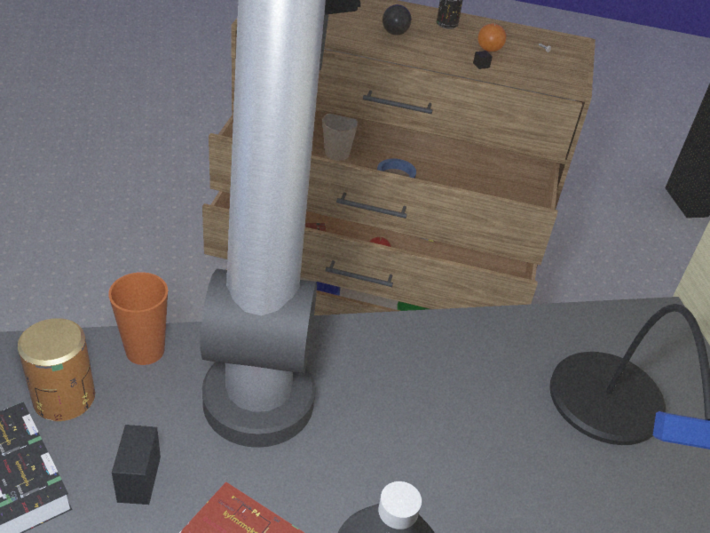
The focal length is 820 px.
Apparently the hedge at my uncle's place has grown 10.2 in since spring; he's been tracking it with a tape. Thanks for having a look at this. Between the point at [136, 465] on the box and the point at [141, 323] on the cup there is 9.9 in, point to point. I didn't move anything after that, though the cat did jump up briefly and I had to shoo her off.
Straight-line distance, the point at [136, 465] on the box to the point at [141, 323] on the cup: 9.9 in.
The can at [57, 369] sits 48.8 in from the camera.
